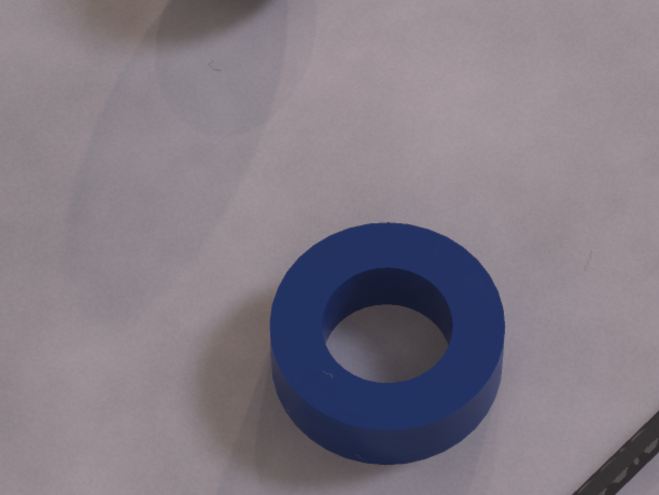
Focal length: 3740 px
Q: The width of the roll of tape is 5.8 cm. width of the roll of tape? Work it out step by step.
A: Physical span ~ 5.8 cm (given)
There's nothing to calculate: the width is 5.8 cm.
